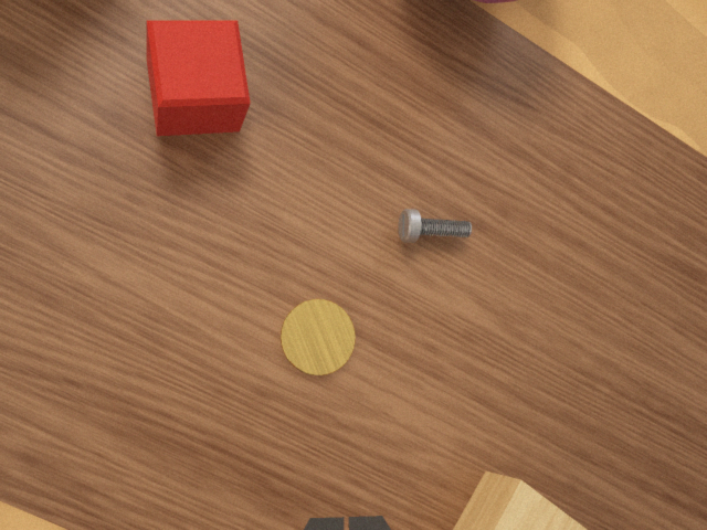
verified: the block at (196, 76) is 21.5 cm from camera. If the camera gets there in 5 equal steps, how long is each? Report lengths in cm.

4.3 cm

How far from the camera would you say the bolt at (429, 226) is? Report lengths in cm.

about 25.4 cm

